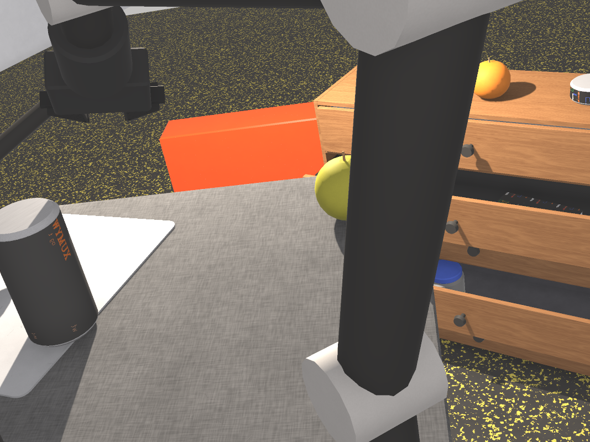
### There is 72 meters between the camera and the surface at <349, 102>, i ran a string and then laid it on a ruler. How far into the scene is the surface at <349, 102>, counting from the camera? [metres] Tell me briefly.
I think there's been a mix-up: it looks like 1.77 meters, not 72 meters.

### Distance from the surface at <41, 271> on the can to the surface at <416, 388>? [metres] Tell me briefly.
It comes to 0.379 meters.

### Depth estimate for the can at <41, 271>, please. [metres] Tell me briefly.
I'd estimate 0.656 meters.

